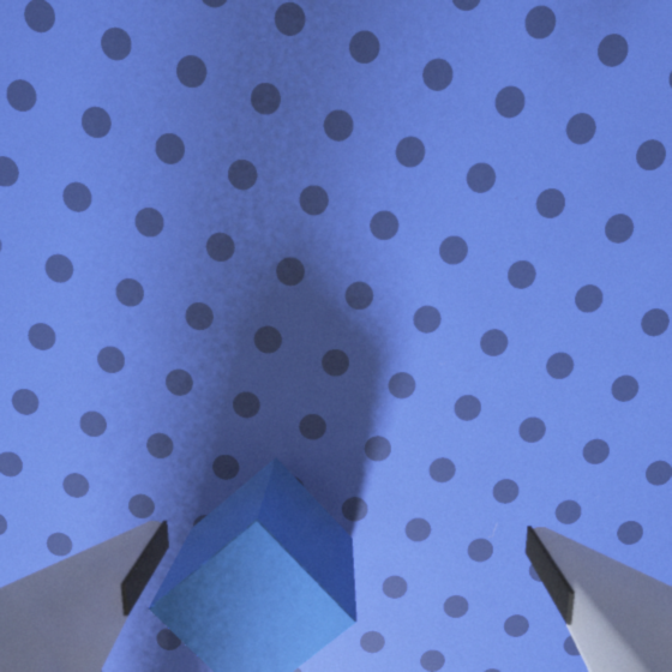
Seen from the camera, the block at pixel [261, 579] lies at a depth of 173 mm.
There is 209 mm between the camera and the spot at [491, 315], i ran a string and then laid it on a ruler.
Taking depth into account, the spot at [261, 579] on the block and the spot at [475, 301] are 139 mm apart.
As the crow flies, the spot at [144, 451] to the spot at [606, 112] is 246 mm.
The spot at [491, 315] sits 209 mm from the camera.
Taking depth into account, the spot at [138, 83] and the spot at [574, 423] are 236 mm apart.
